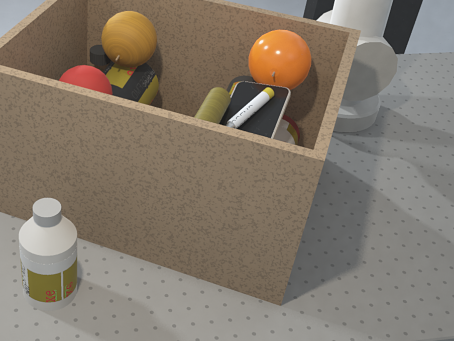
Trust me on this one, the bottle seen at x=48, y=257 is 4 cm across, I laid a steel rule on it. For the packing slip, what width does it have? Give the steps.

Actual span = 4.0 cm (from the question)
So the width is 4.0 cm.
